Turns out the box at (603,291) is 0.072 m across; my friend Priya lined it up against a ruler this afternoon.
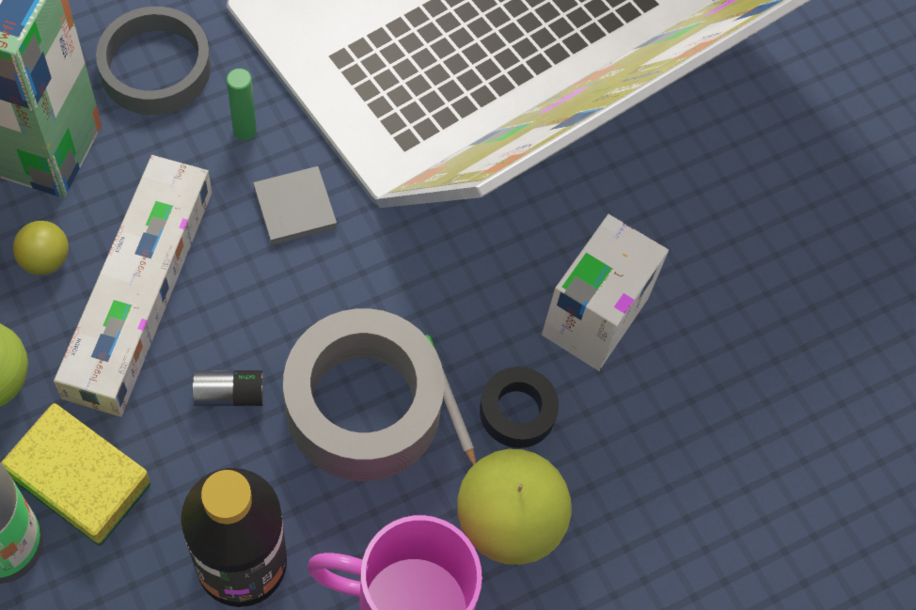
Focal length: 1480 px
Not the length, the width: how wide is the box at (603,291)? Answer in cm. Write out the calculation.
True size ≈ 7.2 cm (given)
Answer: 7.2 cm
